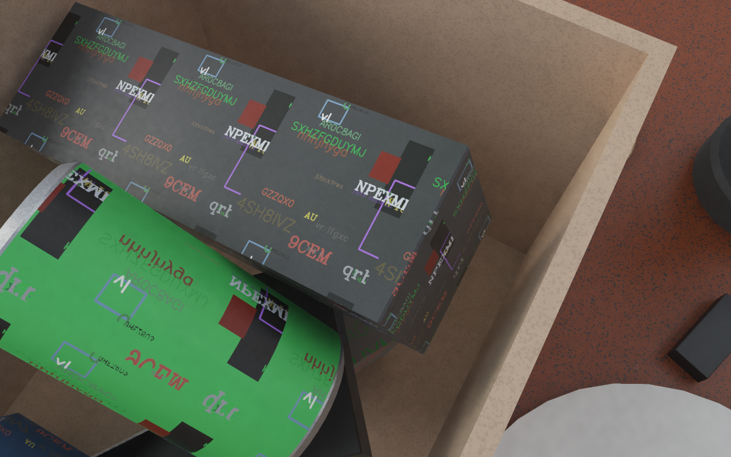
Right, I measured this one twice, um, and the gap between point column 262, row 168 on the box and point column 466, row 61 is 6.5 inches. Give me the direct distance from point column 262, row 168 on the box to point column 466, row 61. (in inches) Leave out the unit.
6.5
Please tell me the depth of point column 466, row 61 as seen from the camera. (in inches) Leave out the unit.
16.3
